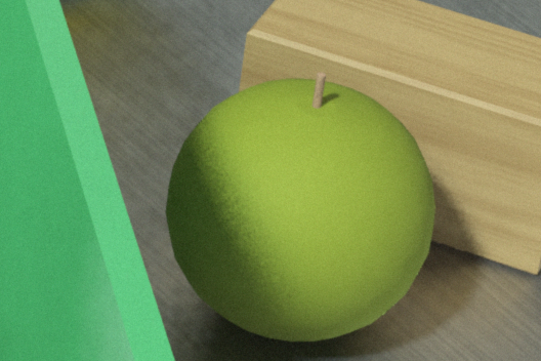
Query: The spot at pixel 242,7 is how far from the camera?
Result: The camera is 100.5 cm from the spot at pixel 242,7.
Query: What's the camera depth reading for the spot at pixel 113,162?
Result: The depth is 92 cm.
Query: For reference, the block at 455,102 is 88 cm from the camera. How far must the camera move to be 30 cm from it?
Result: That would be 58 cm.
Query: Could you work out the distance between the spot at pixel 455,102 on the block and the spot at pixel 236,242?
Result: I get 9.5 cm.
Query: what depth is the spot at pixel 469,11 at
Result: 102.4 cm from the camera.
